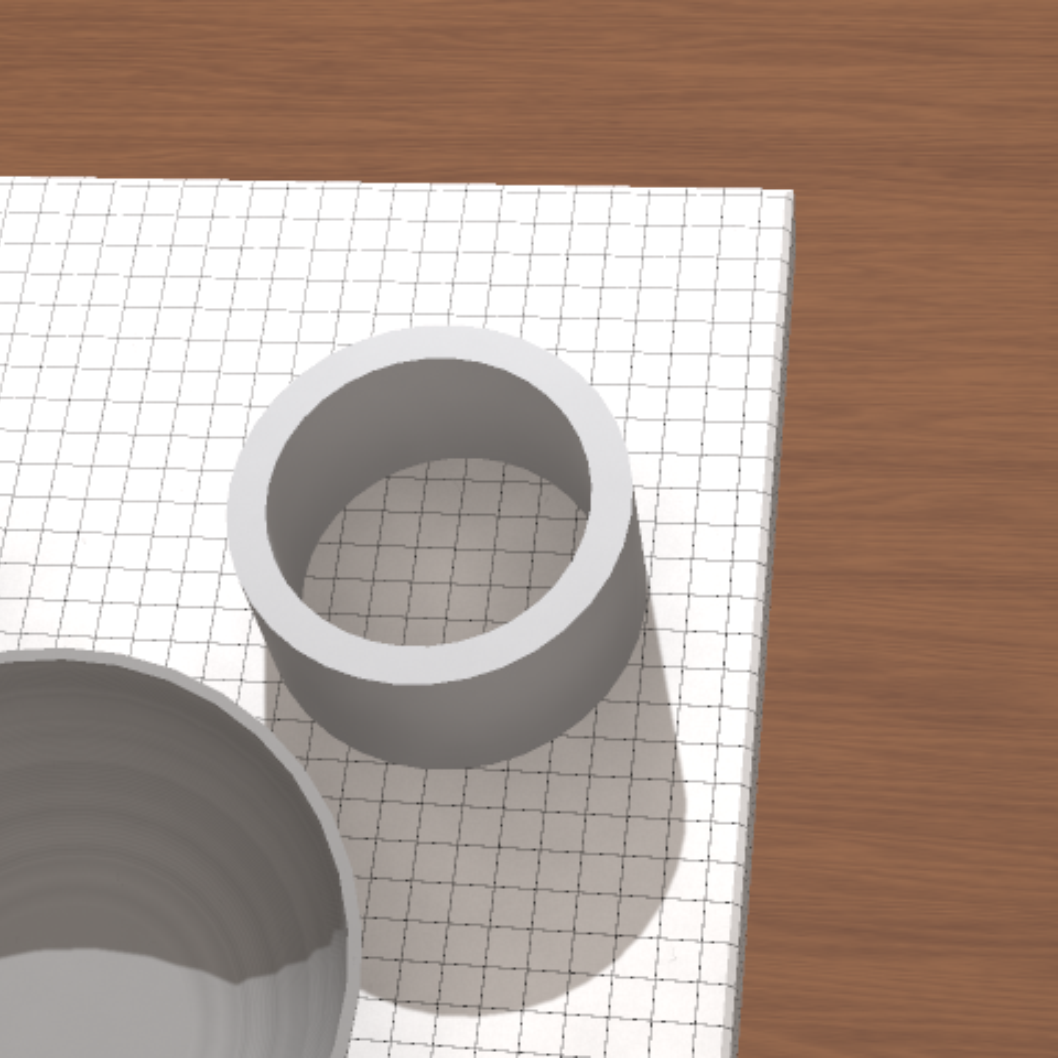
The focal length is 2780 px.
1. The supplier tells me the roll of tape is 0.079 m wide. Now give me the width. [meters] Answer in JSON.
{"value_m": 0.079}
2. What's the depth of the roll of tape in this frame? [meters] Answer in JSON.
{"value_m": 0.592}
